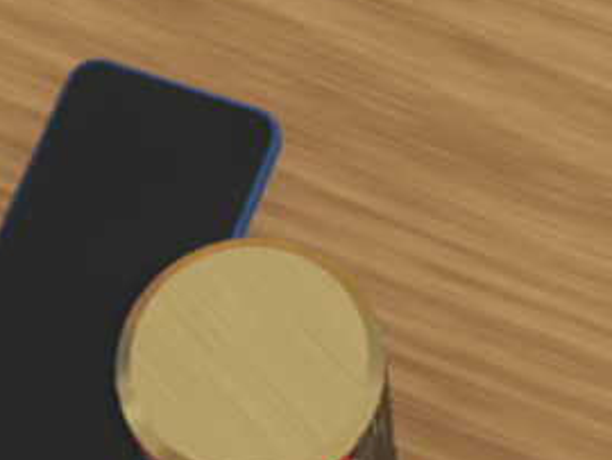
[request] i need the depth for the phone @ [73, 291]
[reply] Roughly 27.9 inches
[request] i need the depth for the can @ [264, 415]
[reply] Roughly 22.5 inches
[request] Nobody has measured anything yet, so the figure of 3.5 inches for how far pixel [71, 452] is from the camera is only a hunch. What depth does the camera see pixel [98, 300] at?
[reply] Roughly 27.8 inches
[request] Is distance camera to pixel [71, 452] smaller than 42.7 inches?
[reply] Yes
